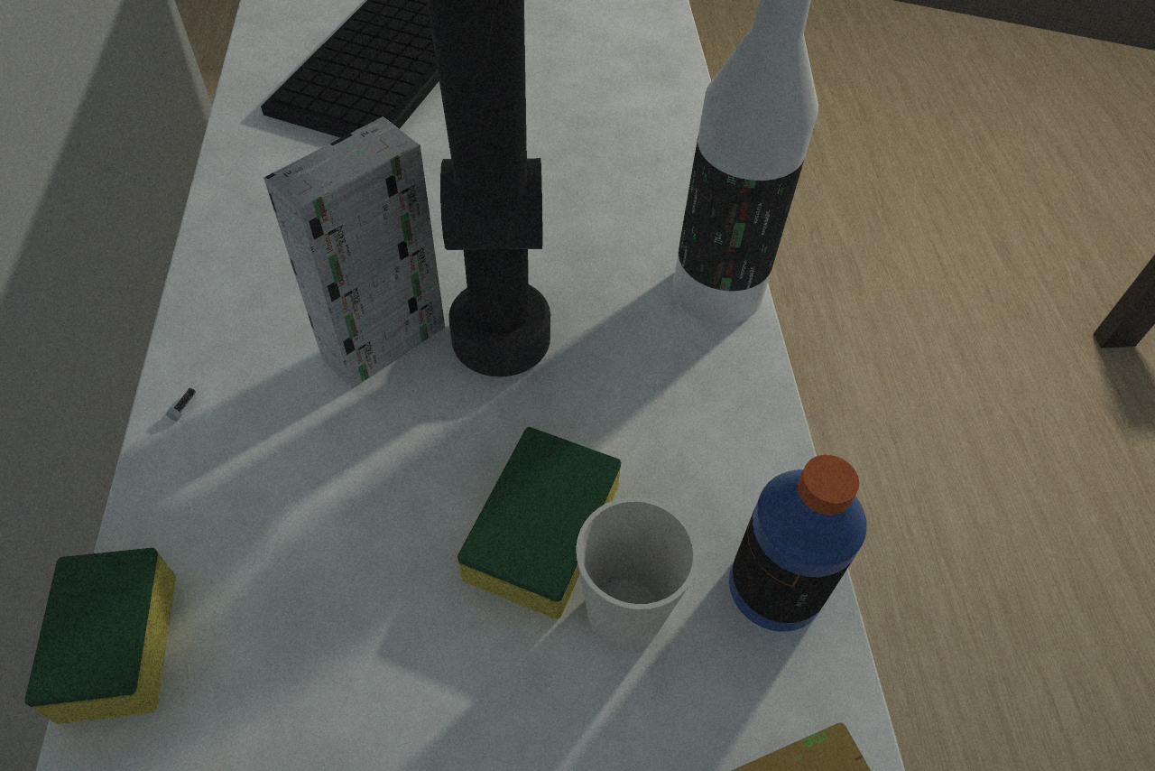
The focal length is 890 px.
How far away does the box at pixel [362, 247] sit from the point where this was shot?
59 cm

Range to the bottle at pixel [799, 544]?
49 cm

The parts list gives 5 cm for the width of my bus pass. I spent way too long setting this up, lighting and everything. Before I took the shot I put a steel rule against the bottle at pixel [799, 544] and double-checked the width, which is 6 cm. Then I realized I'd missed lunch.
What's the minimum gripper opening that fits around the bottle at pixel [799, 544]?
6 cm

